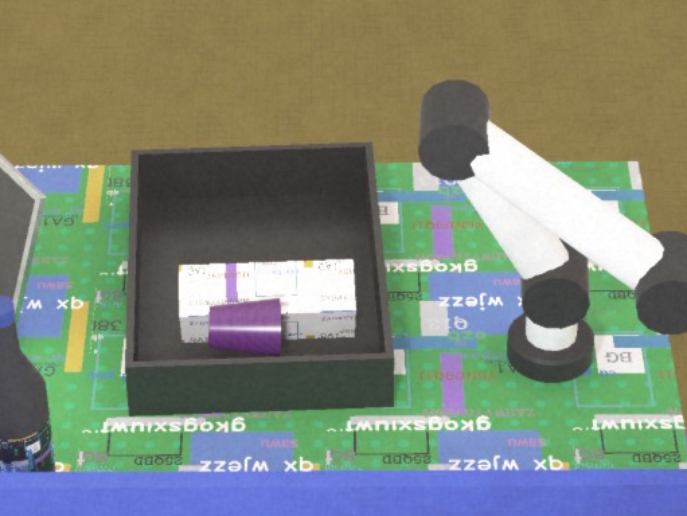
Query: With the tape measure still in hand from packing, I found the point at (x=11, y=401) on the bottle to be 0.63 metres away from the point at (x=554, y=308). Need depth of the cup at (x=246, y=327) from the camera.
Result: 2.62 metres
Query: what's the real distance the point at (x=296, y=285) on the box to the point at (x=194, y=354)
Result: 0.15 metres
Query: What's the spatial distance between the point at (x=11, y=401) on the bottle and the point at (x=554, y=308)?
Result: 0.63 metres
